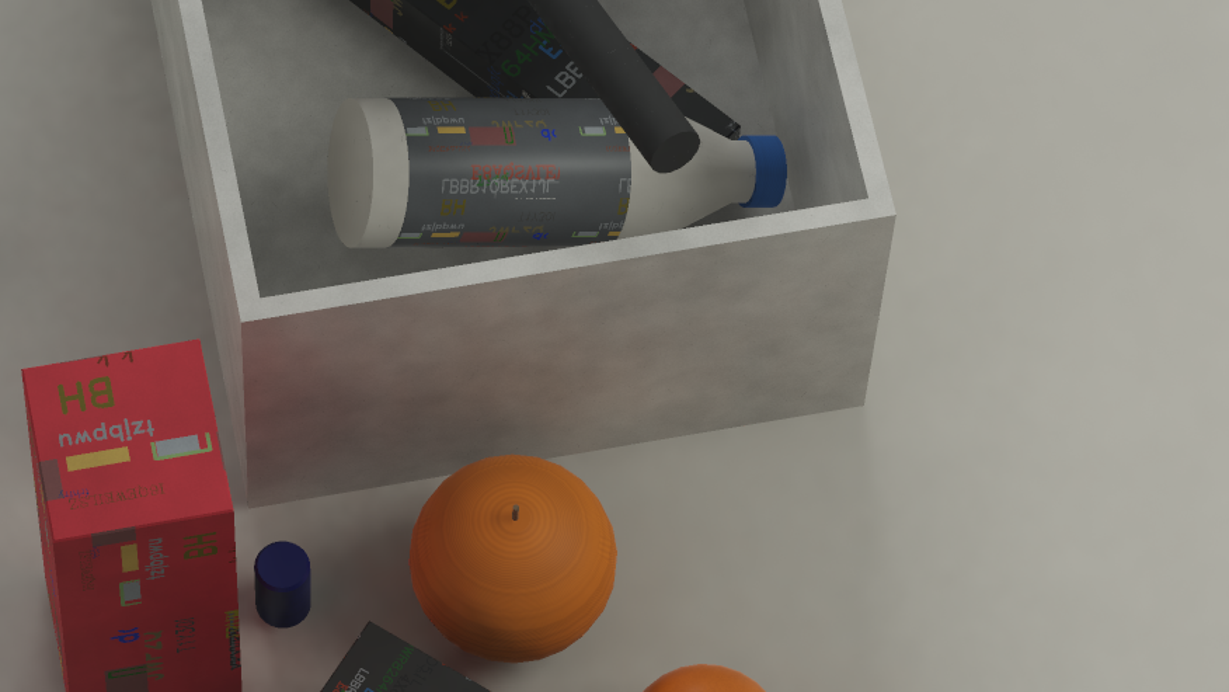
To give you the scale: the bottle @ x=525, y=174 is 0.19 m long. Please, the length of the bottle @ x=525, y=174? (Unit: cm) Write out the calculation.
Real size = 19.0 cm, as given
Answer: 19.0 cm
